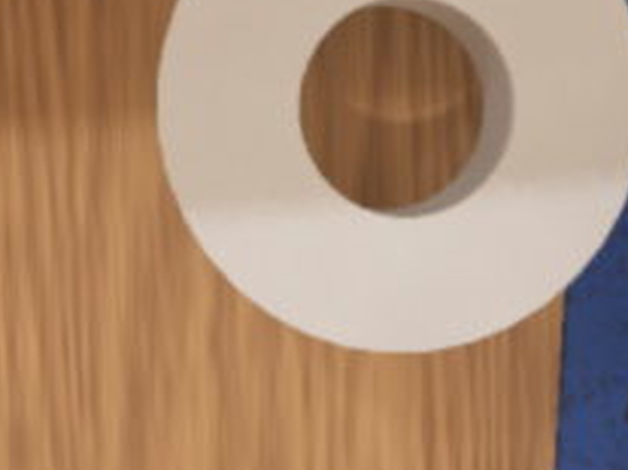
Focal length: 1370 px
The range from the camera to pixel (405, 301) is 202 mm.
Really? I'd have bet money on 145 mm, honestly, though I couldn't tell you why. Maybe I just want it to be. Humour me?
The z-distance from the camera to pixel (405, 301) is 202 mm.
